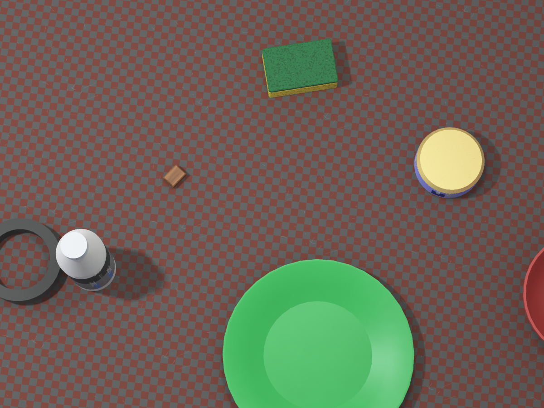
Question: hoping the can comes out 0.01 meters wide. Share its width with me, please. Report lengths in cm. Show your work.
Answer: Distance ~ 165.6 cm
Edges: (418, 147), (479, 177)
Size in pixels = sqrt((479 - 418)**2 + (177 - 147)**2) = 68 px
Focal length ~ 1330 px
Actual size = distance * size in pixels / focal length = 165.6 * 68 / 1330 = 8.5 cm
